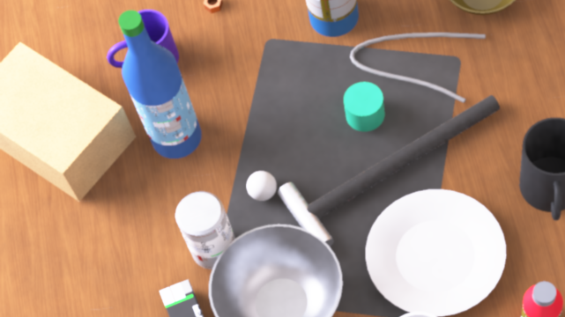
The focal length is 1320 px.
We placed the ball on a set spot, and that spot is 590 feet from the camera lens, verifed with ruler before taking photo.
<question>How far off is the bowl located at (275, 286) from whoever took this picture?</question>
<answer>Approx. 6.1 feet</answer>
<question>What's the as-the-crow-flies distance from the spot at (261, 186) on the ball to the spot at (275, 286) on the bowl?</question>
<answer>Approx. 0.5 feet</answer>
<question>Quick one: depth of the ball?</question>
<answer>Roughly 6.2 feet. The 590 feet figure must have the wrong number or unit.</answer>
